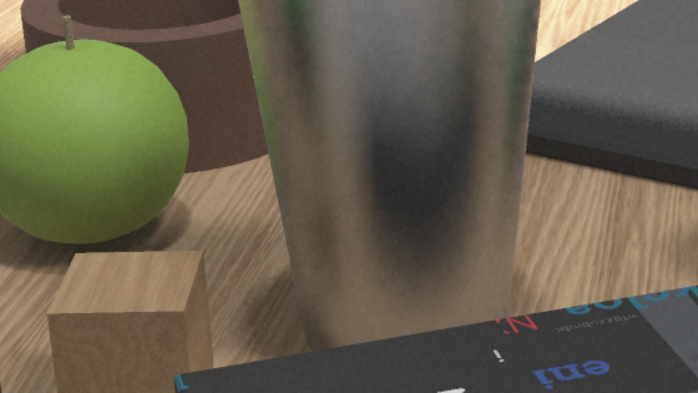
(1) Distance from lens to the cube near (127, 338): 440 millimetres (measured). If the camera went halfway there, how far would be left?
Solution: 220 millimetres
